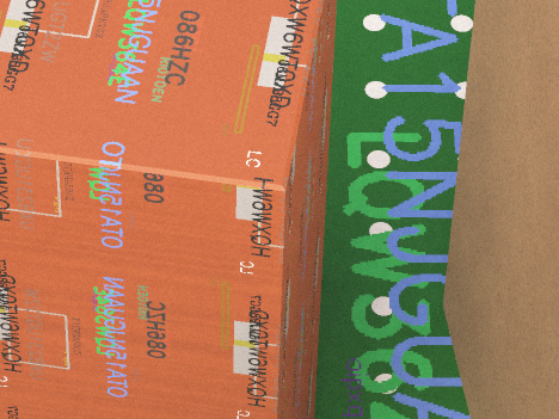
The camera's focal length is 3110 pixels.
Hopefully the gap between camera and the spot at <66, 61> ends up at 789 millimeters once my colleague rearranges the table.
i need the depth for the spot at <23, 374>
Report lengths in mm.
About 649 millimeters.

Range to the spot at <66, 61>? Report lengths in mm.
About 604 millimeters.

